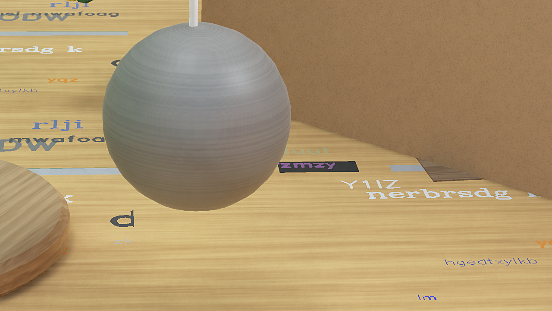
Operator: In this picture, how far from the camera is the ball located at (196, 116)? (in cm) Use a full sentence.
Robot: The ball located at (196, 116) has a depth from the camera of 49.4 cm.
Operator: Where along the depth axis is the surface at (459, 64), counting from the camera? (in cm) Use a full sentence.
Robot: The surface at (459, 64) sits 67 cm from the camera.
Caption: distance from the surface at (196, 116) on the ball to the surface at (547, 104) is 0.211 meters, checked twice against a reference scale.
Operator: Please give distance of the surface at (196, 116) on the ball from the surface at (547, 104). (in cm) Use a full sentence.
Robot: The vector from the surface at (196, 116) on the ball to the surface at (547, 104) has a length of 21.1 cm.
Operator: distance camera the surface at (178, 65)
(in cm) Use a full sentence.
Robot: The z-distance from the camera to the surface at (178, 65) is 50 cm.
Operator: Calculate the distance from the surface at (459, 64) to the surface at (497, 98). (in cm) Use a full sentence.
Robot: The direct distance between the surface at (459, 64) and the surface at (497, 98) works out to 2.3 cm.
